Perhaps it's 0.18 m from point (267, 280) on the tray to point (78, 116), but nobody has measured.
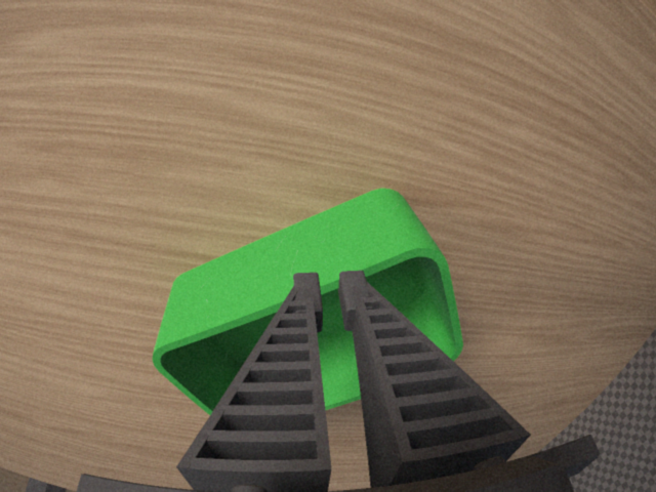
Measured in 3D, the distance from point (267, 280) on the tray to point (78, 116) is 0.107 m.
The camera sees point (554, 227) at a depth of 0.194 m.
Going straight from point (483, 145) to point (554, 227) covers 0.079 m.
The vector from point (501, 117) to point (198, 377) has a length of 0.191 m.
